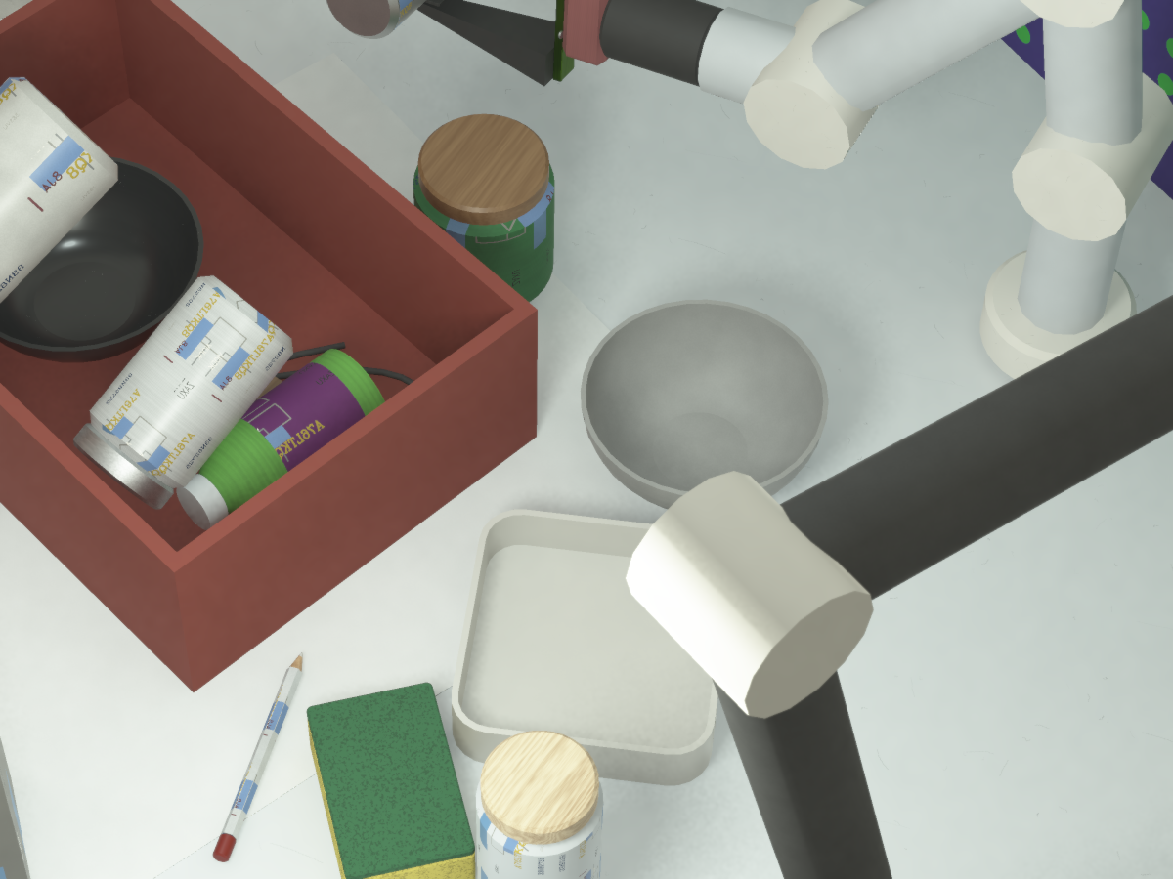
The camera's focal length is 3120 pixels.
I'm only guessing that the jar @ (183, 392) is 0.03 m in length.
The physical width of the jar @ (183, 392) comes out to 0.07 m.
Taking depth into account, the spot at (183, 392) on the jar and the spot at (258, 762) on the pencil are 0.21 m apart.
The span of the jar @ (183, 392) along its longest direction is 0.12 m.
